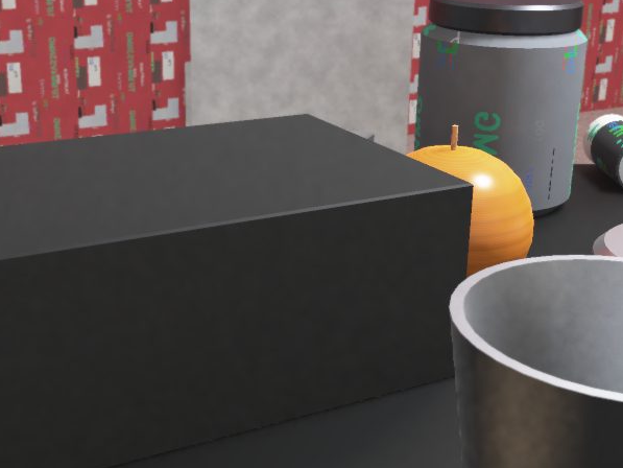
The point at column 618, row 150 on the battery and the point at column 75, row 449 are 39.3 cm apart.
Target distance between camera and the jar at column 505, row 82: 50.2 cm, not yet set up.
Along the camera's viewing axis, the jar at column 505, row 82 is 51.9 cm out.
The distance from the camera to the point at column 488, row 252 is 40.8 cm.
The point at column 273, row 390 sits 33.8 cm from the camera.
